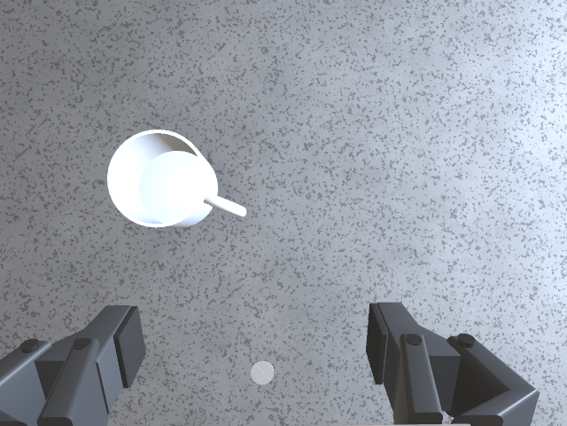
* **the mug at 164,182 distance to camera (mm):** 395
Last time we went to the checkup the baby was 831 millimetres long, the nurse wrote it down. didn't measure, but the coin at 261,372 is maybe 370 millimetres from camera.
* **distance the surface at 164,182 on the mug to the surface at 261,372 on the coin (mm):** 217
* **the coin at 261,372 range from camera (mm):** 392
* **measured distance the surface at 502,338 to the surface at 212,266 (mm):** 314
